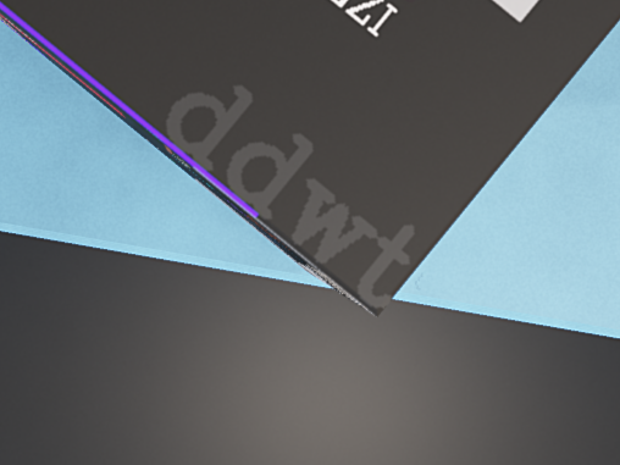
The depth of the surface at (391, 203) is 0.242 m.
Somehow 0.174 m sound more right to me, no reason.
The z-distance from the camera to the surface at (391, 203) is 0.242 m.
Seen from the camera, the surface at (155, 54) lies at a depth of 0.24 m.
